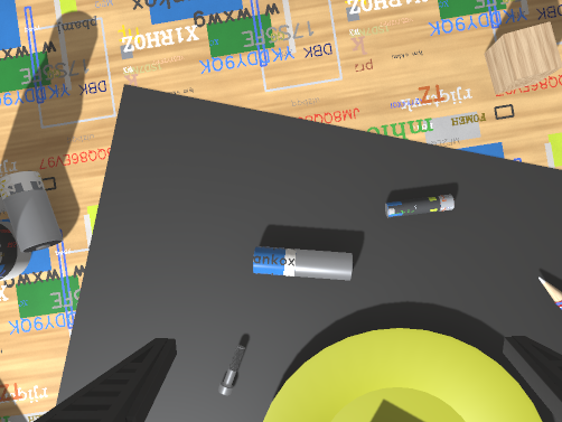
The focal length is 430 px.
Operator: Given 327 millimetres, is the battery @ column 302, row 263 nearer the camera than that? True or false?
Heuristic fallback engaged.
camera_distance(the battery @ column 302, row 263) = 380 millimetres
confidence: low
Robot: True
